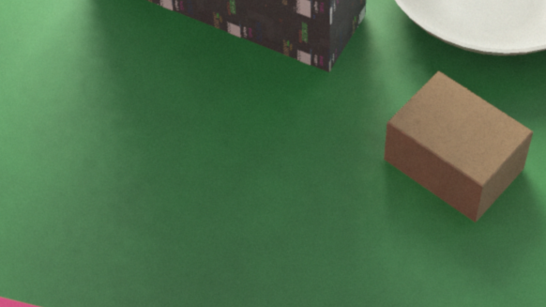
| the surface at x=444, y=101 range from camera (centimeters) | 74.5 |
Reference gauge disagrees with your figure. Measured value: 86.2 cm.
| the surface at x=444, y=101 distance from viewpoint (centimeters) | 86.2 |
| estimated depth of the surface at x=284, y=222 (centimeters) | 86.6 |
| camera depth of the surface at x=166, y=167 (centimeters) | 89.5 |
